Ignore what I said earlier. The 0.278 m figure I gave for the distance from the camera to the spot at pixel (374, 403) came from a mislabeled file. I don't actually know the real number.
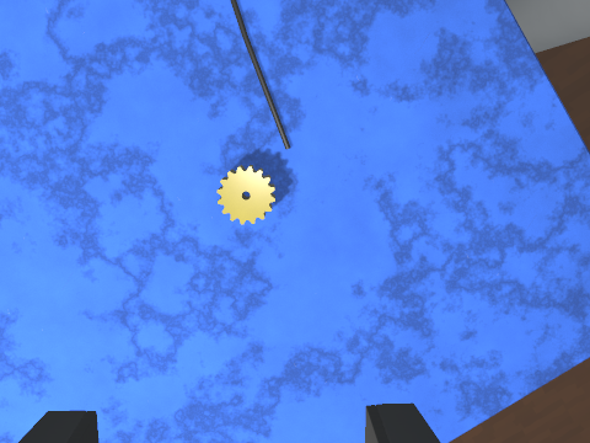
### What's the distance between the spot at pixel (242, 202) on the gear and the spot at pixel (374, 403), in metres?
0.199

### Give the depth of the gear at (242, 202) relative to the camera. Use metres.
0.39

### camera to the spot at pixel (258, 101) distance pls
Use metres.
0.401

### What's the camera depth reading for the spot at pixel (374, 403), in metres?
0.443

